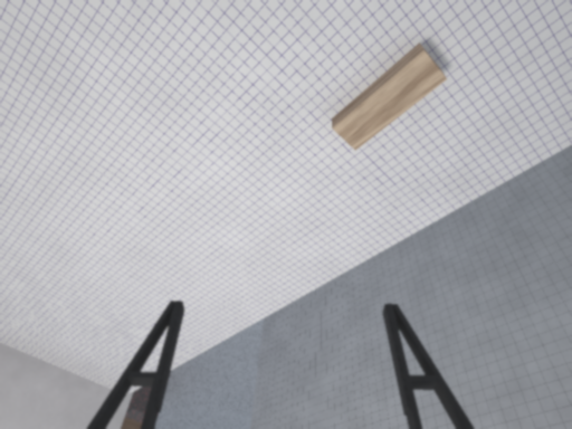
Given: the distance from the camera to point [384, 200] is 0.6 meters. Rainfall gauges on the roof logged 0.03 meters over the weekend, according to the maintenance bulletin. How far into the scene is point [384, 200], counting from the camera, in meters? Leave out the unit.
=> 0.6
